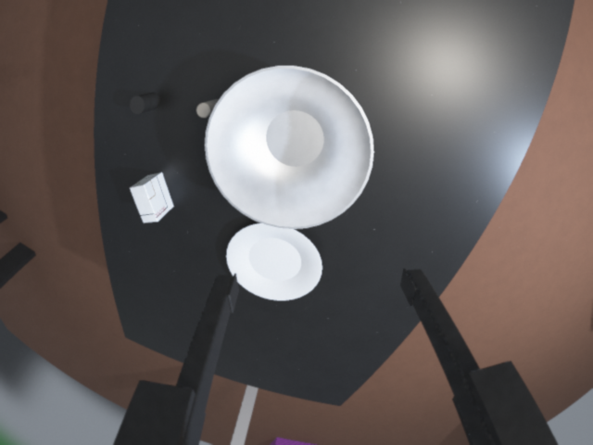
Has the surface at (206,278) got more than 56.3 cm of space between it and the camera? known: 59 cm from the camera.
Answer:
yes
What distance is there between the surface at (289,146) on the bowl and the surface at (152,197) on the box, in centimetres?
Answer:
It comes to 24.8 cm.
